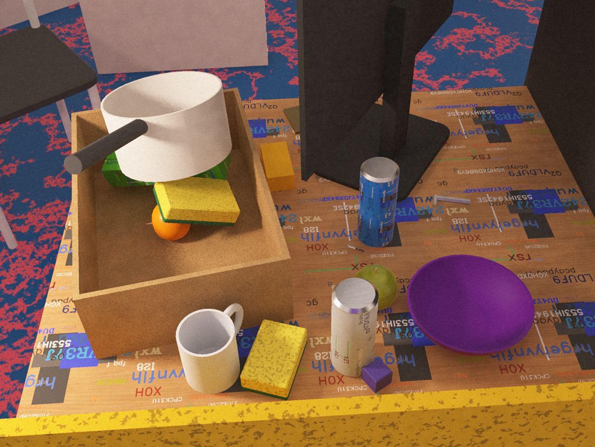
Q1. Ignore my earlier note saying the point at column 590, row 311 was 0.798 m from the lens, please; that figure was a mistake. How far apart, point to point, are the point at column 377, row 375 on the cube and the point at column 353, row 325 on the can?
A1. roughly 0.089 m

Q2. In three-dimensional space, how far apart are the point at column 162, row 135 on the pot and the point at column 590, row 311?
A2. roughly 0.613 m

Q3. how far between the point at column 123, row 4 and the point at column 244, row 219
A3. roughly 1.88 m

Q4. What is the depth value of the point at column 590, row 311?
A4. roughly 0.919 m

